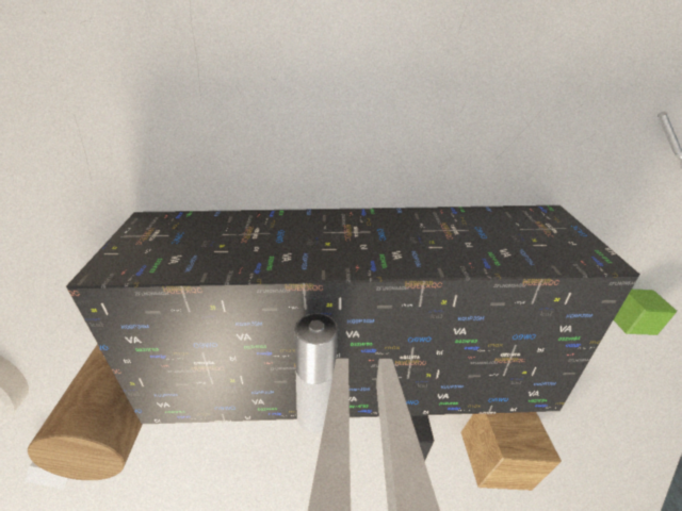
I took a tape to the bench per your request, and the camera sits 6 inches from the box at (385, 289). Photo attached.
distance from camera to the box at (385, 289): 6 inches
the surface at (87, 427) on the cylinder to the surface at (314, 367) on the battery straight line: 5 inches
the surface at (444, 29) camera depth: 6 inches
